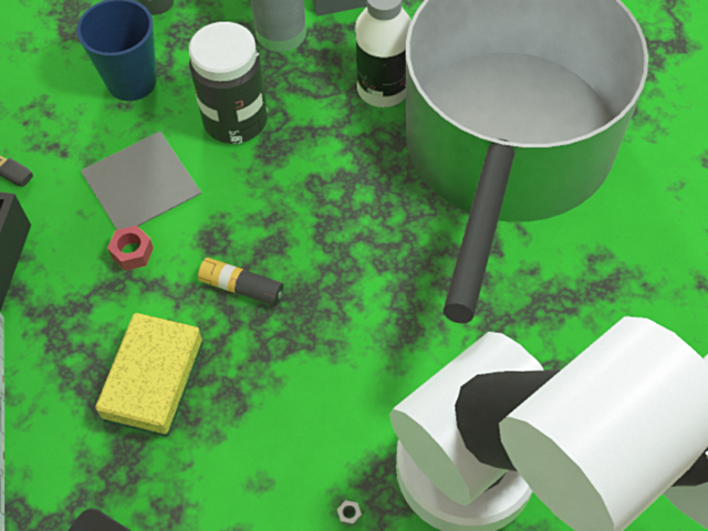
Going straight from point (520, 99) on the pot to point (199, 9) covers 13 inches.
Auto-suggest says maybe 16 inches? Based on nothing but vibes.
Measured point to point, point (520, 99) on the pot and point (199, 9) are 13 inches apart.
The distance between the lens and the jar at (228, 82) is 35 inches.
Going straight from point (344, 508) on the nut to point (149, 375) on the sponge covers 7 inches.
